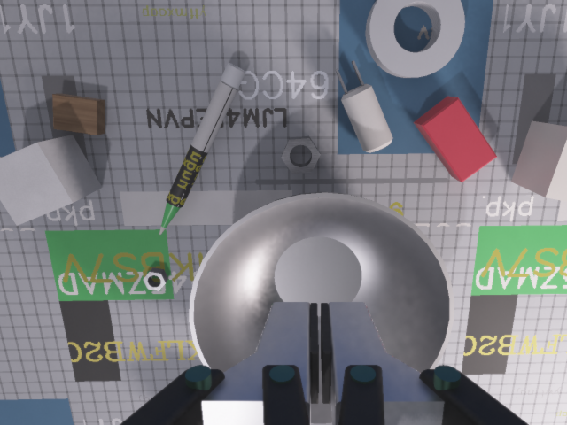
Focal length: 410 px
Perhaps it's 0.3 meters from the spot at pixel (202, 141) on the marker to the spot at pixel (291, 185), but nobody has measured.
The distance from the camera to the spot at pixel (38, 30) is 0.304 meters.
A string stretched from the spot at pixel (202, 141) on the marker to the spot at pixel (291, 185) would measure 0.075 meters.
